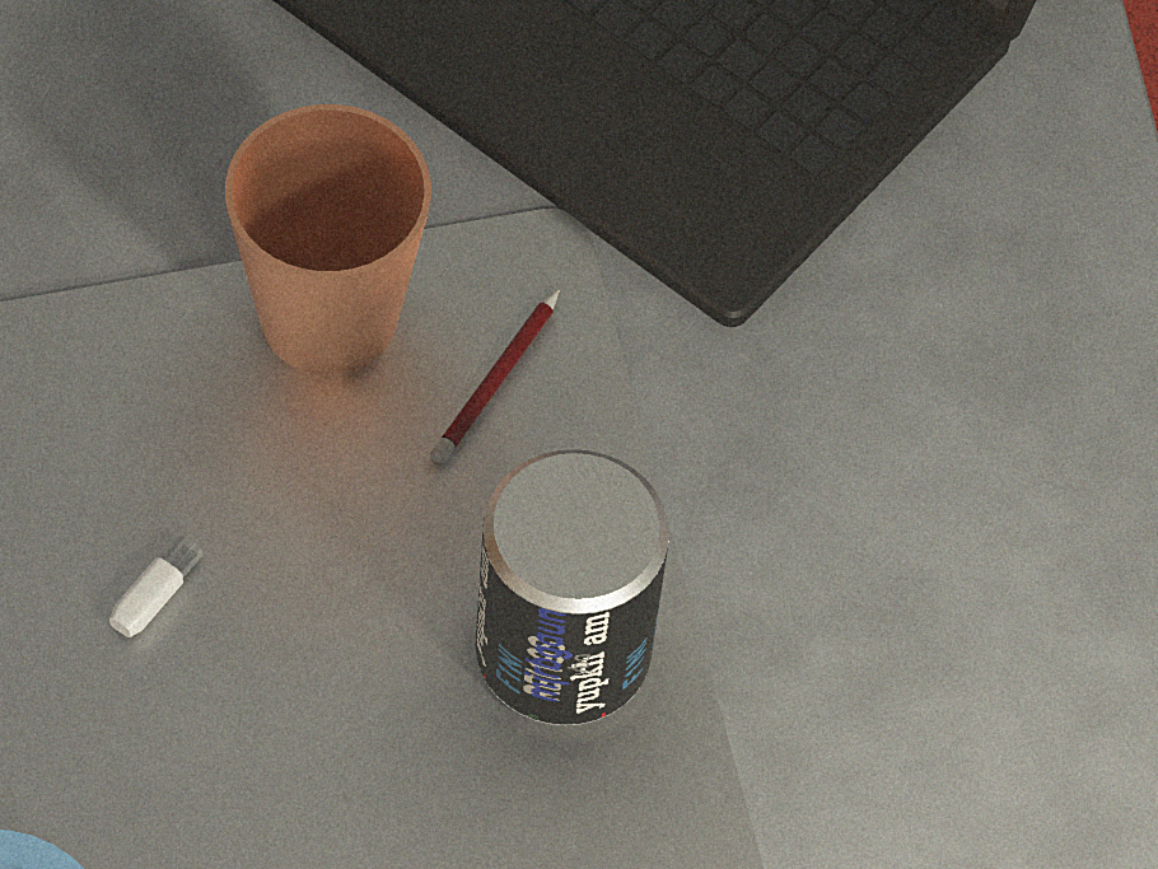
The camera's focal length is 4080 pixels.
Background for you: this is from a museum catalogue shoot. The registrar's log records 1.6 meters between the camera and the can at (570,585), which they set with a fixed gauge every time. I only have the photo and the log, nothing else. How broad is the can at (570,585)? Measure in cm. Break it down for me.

Depth = 160.0 cm (given)
Opposite edges: (480, 578), (660, 596)
Apparent size = √((660 − 480)² + (596 − 578)²) = 181 px
Real size = depth × apparent size / focal length = 160.0 × 181 / 4080 = 7.1 cm
